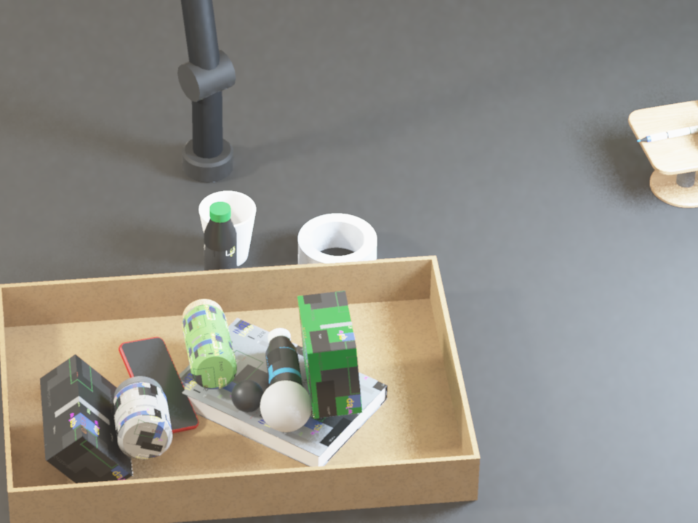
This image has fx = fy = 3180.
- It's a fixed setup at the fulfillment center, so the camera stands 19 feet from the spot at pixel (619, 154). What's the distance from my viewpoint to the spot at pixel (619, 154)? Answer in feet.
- 19 feet
